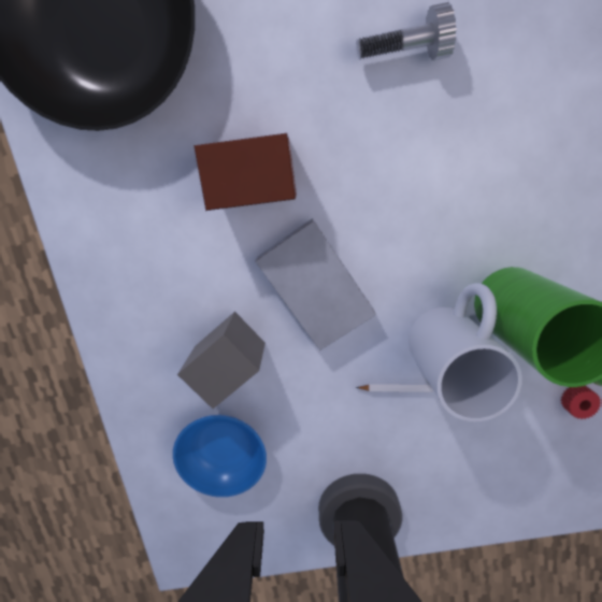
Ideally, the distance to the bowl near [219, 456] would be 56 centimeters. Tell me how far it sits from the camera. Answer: approx. 47.9 centimeters
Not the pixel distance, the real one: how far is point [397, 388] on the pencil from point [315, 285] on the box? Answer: approx. 14 centimeters
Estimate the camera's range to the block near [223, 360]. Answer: approx. 38.1 centimeters
